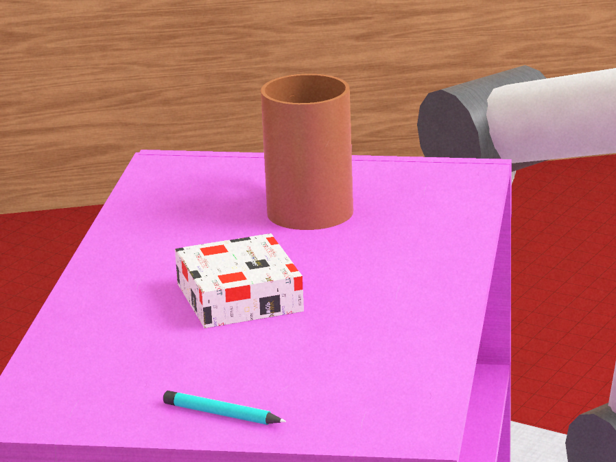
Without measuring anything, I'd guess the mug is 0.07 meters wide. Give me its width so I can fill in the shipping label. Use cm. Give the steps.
Distance from the camera ≈ 166.4 cm
Edges: (264, 153), (351, 150)
Span in the image = √((351 - 264)² + (153 - 150)²) = 87 px
Focal length ≈ 2130 px
Real span = distance from the camera · span in the image / focal length = 166.4 · 87 / 2130 = 6.8 cm
